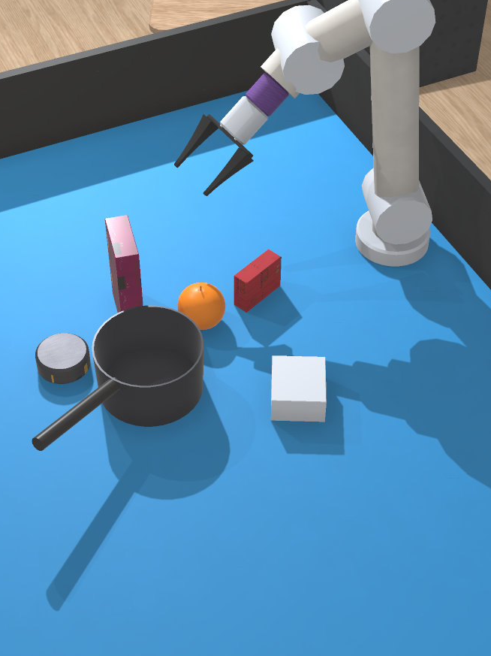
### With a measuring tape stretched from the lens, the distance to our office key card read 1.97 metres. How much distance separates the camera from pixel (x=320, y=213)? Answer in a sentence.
In camera coordinates, pixel (x=320, y=213) has a depth of 2.18 metres.

